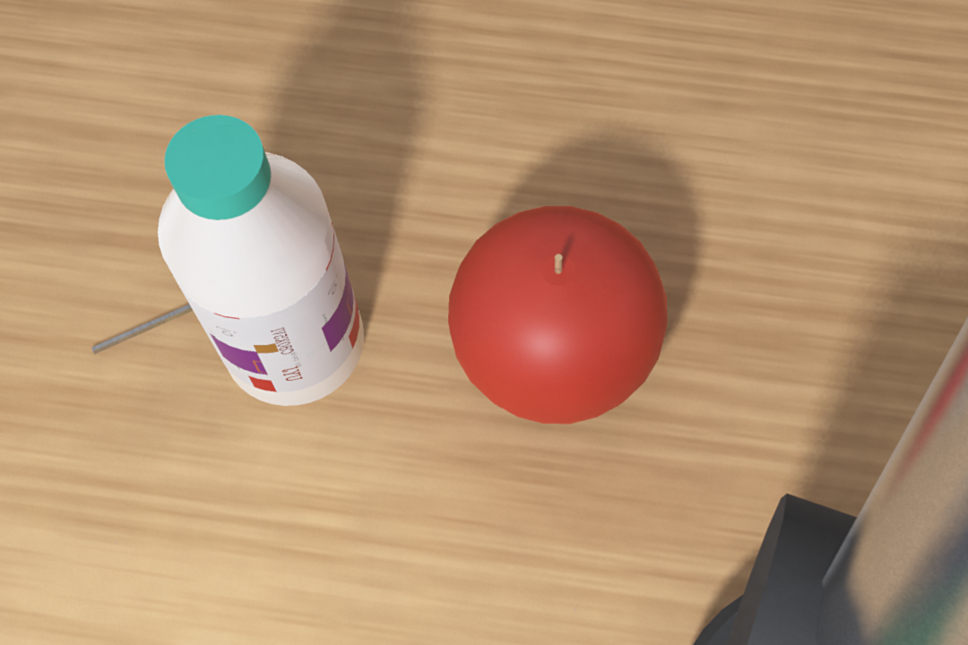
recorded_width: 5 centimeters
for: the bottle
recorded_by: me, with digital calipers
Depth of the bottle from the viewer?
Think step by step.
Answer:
Physical size ≈ 5.0 cm (from the question)
Endpoints: (187, 298), (330, 218)
Size in the image = √((330 − 187)² + (298 − 218)²) = 164 px
Focal length ≈ 1370 px
Depth = focal length × physical size ÷ size in the image = 1370 × 5.0 ÷ 164 = 41.8 cm
